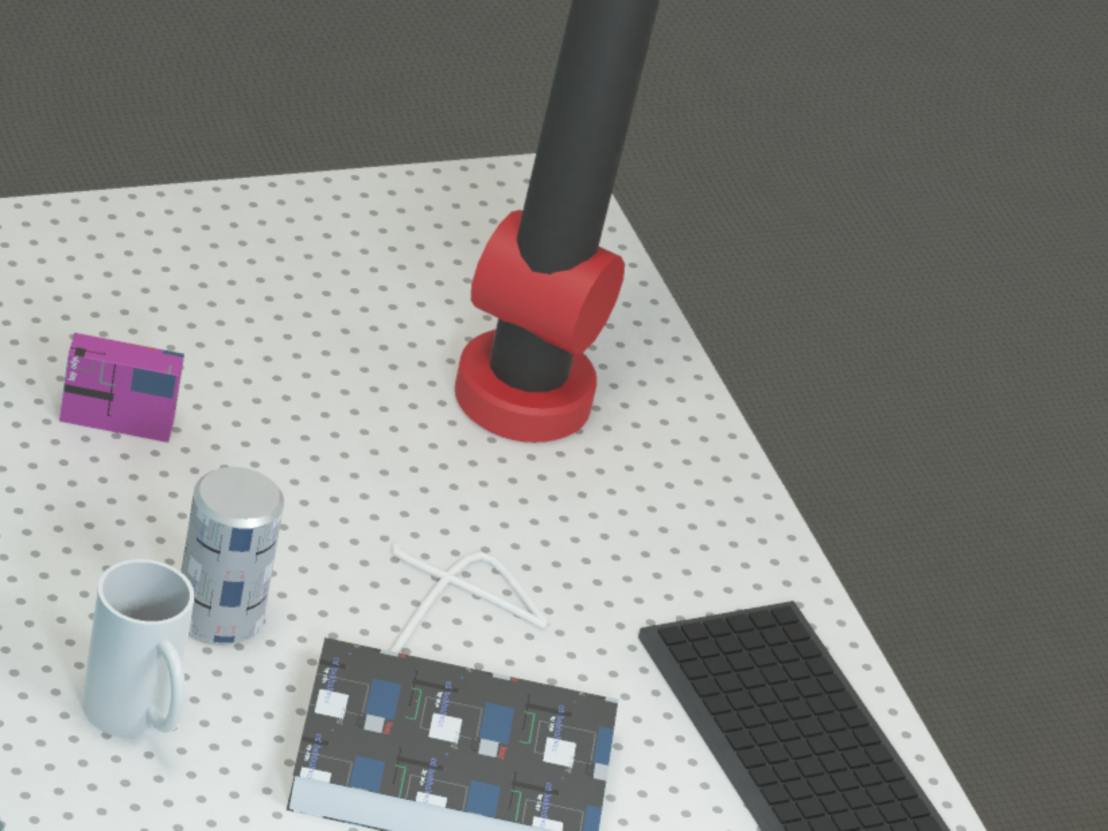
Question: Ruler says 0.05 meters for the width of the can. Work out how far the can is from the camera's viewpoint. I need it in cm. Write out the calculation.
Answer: True size ≈ 5.0 cm (as stated)
Endpoints: (185, 548), (271, 562)
Apparent size = √((271 - 185)² + (562 - 548)²) = 87 px
Focal length ≈ 4490 px
Distance from the camera = focal length · true size / apparent size = 4490 · 5.0 / 87 = 258.0 cm
